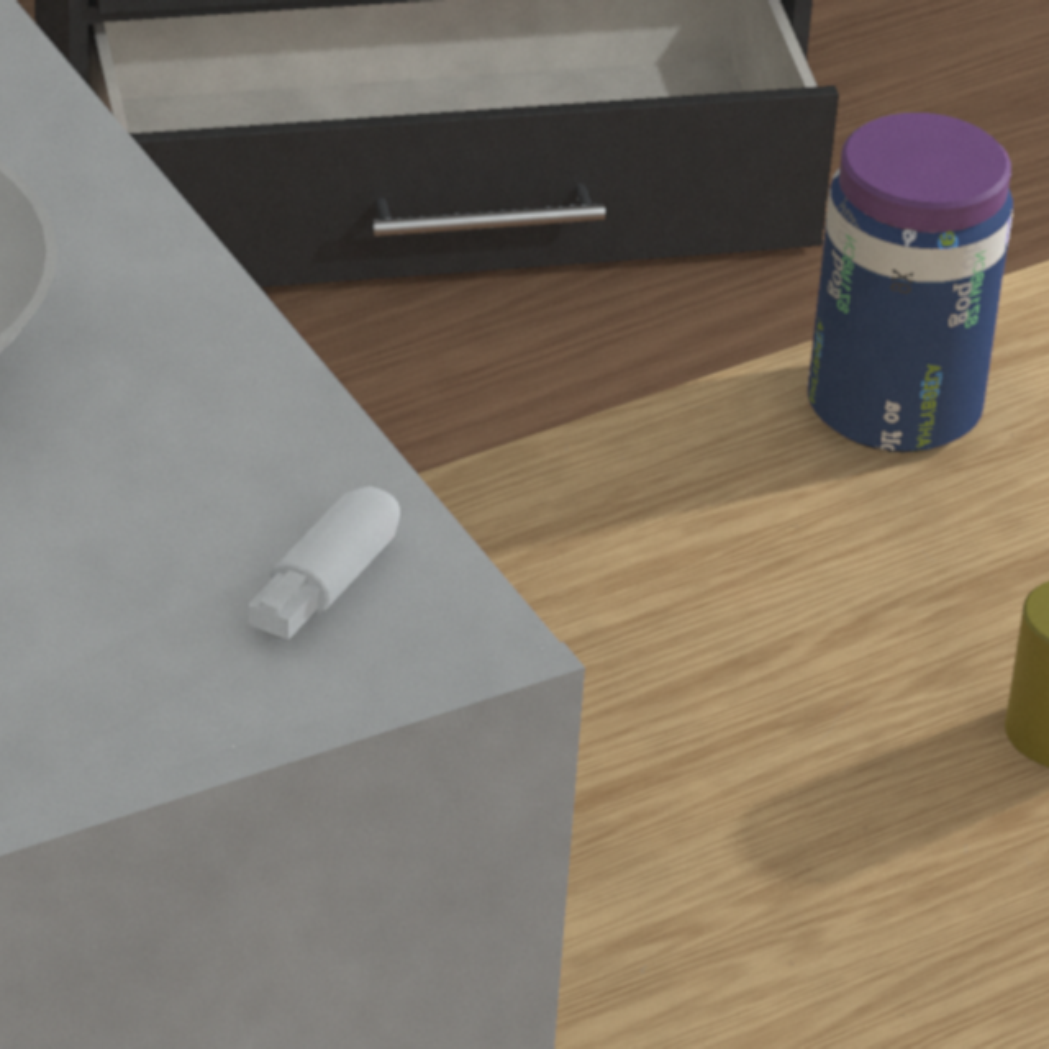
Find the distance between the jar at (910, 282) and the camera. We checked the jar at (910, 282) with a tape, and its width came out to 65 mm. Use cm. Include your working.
Real span ≈ 6.5 cm, as given
Edge pixels: (821, 271), (998, 293)
Span in the image = sqrt((998 - 821)^2 + (293 - 271)^2) = 178 px
Focal length ≈ 4580 px
Depth = focal length * real span / span in the image = 4580 * 6.5 / 178 = 167.2 cm
